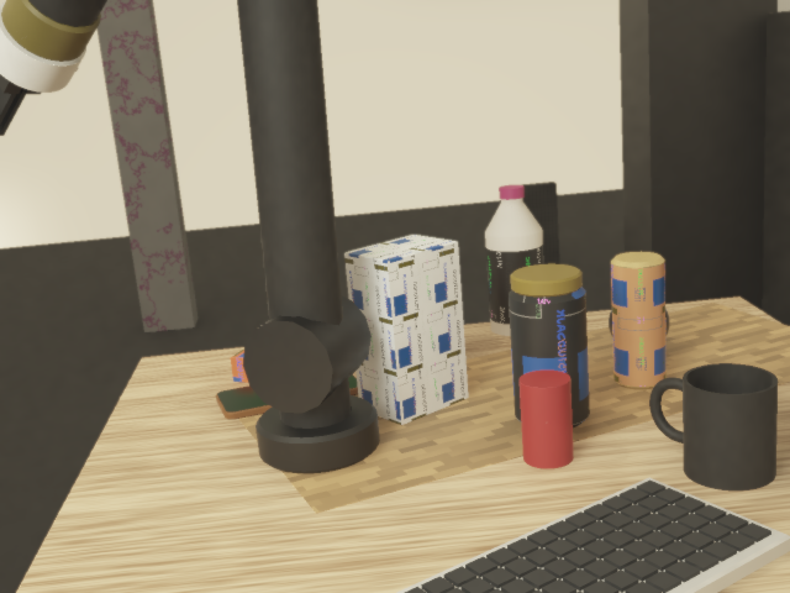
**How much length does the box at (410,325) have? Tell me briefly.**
It's about 18 centimetres long.

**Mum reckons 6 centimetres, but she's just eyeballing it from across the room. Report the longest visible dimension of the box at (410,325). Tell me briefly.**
Roughly 18 centimetres.

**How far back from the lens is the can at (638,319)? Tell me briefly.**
It's about 99.6 centimetres away.

